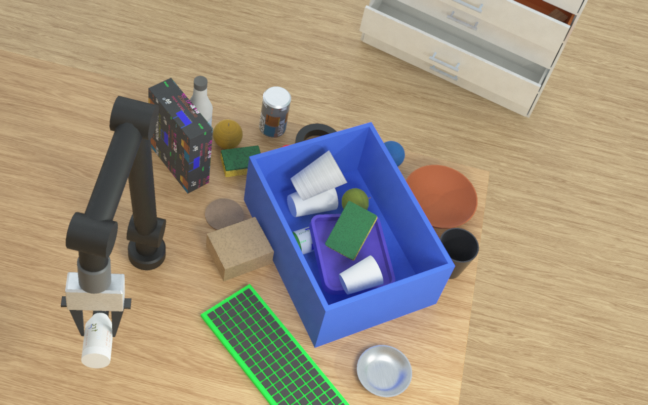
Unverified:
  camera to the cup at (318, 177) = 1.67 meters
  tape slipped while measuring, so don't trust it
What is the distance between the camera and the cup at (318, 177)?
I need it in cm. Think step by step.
Actual size: about 6.9 cm
Opposite edges: (309, 164), (325, 191)
Size in pixels = sqrt((325 - 309)^2 + (191 - 164)^2) = 31 px
Focal length: about 990 px
Distance from the camera = focal length * actual size / size in pixels = 990 * 6.9 / 31 = 220.4 cm
